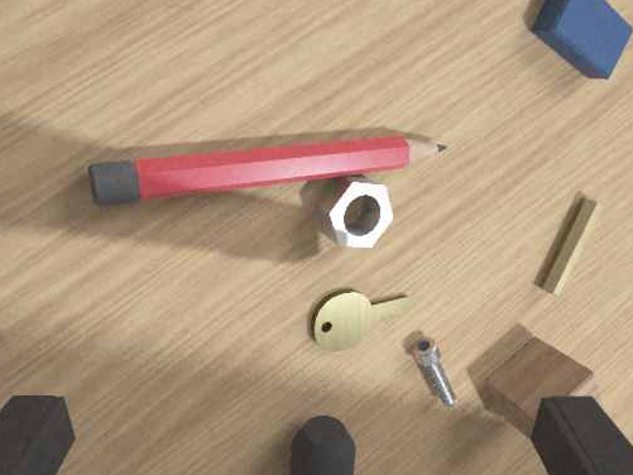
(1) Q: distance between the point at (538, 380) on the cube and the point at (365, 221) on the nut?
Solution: around 4.3 in
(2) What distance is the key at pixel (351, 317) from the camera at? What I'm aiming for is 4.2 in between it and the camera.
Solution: around 6.4 in
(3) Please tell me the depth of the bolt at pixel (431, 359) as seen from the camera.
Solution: around 7 in
